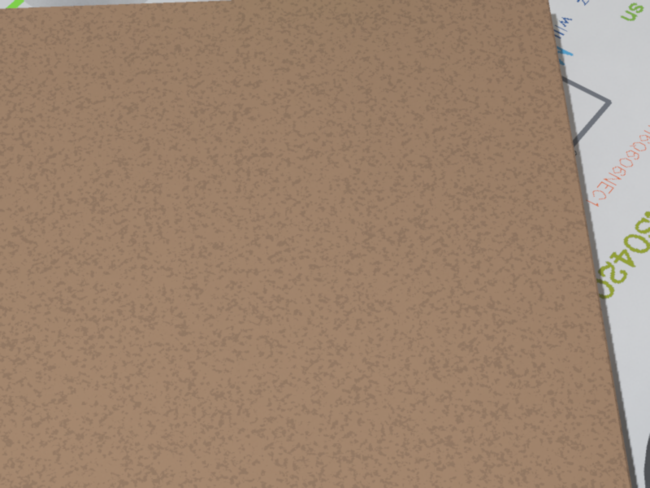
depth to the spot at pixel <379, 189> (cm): 70.5
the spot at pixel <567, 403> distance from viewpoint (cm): 64.7
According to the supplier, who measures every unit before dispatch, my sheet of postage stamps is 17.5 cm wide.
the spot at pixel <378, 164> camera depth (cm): 71.2
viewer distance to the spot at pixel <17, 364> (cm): 65.7
